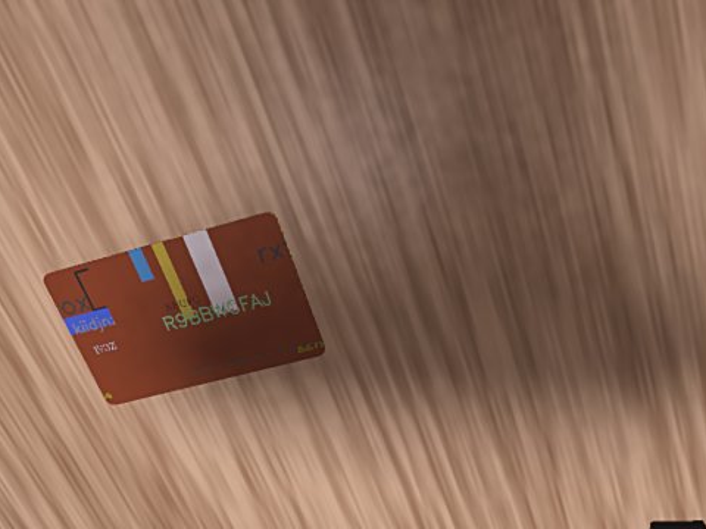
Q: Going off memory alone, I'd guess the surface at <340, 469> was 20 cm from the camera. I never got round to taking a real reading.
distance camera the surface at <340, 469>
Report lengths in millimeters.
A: 223 mm.
